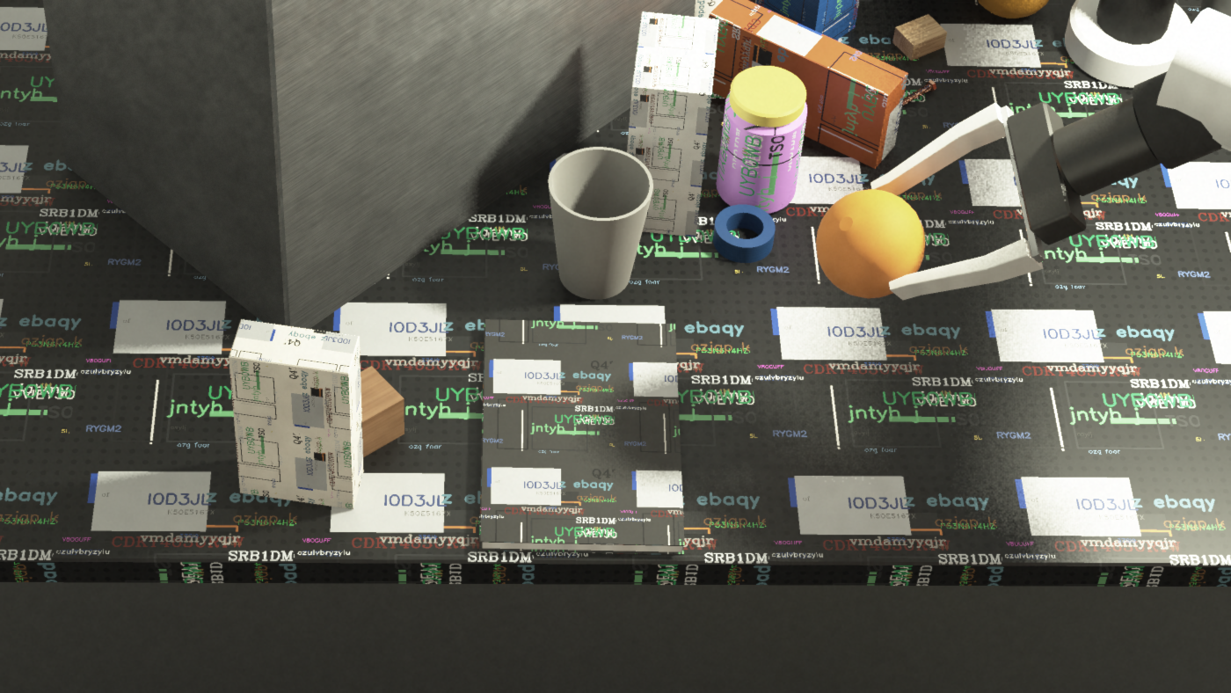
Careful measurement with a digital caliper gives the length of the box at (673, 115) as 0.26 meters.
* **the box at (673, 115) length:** 0.26 meters
